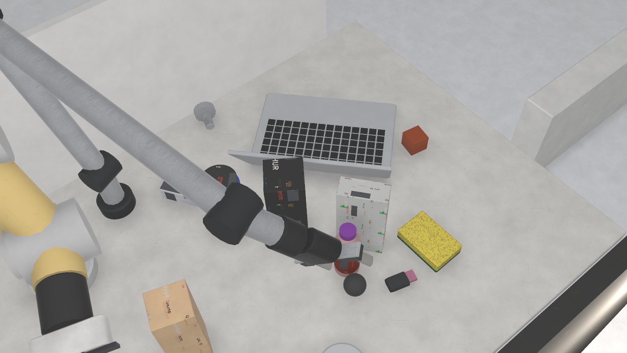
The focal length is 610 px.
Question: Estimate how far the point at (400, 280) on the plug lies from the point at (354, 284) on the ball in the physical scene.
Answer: 9.2 cm

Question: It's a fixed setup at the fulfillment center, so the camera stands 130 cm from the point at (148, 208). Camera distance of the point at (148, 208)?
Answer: 130 cm

